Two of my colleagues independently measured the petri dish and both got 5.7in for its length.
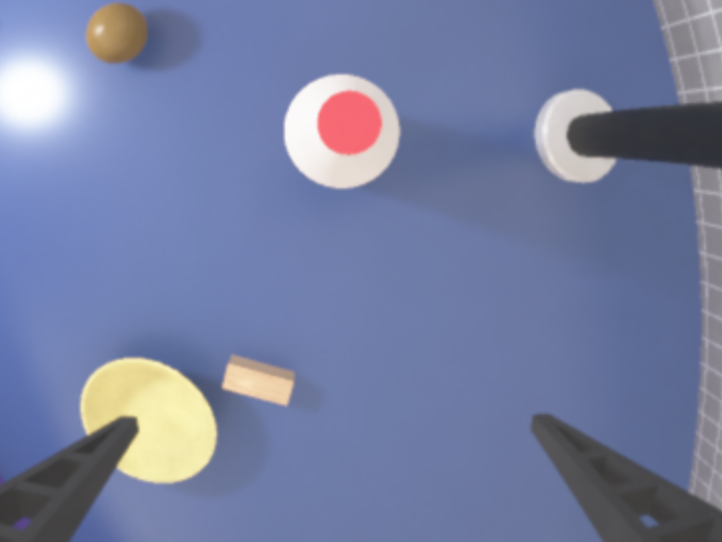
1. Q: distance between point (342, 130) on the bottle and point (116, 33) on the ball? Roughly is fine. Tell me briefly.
roughly 10in
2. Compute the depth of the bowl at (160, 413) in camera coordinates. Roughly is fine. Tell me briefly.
Estimated at 18in.
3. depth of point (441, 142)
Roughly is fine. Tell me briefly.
About 17in from the camera.
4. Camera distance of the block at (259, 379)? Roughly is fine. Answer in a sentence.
That's 18in.
